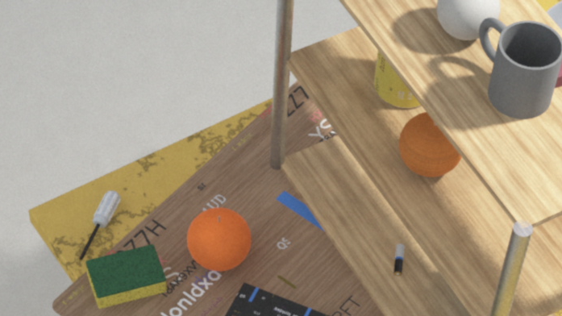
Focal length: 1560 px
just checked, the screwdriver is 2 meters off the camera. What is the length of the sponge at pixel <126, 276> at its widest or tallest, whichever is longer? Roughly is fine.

approximately 0.1 meters

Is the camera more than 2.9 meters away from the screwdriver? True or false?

false

